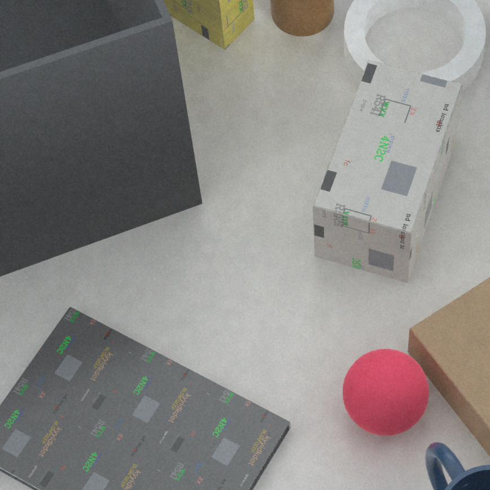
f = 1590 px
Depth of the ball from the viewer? About 1010mm.
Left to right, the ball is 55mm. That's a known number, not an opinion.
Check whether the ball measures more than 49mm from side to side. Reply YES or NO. YES.
